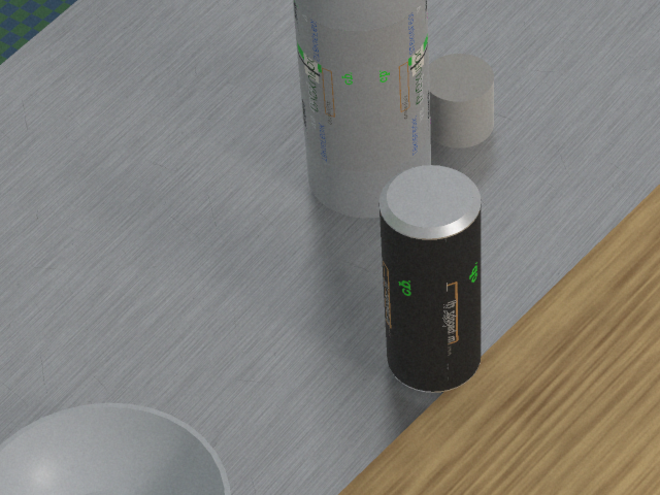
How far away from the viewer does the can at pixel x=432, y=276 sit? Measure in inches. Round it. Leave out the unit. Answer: 43
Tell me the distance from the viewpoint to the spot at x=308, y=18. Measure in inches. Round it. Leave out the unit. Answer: 46
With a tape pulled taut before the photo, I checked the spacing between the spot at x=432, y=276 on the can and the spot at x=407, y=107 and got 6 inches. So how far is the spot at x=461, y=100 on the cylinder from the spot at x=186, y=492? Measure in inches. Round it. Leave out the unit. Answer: 12
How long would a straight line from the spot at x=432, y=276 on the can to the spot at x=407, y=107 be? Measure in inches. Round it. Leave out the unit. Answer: 6
